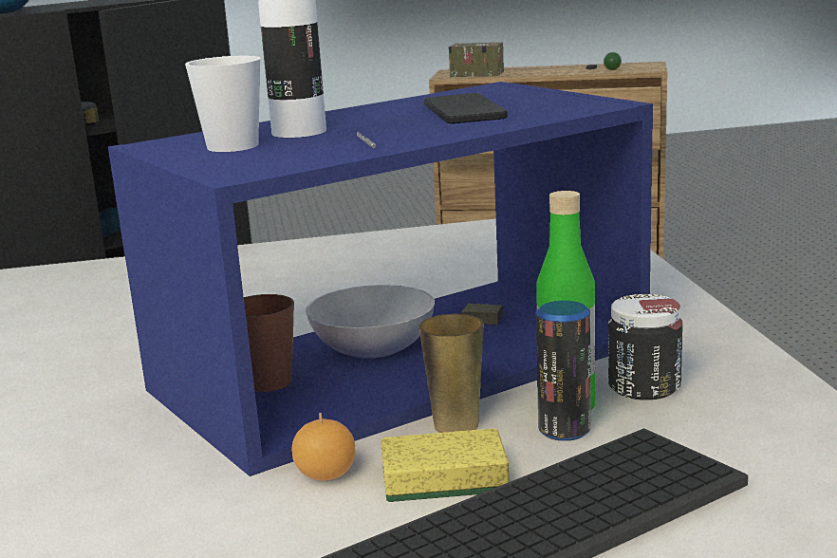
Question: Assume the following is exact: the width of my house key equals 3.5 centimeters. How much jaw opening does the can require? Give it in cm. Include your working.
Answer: Depth: about 112.6 cm
Edges: (537, 371), (589, 371)
Size in the image = 589 - 537 = 52 px
Focal length: about 1140 px
True size = depth * size in the image / focal length = 112.6 * 52 / 1140 = 5.1 cm
